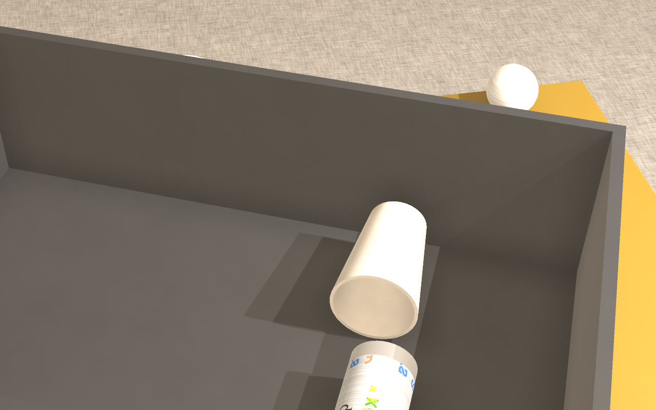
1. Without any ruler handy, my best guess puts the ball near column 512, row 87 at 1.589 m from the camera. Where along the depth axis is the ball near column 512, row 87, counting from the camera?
1.138 m
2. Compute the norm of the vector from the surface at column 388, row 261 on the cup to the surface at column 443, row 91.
1.646 m
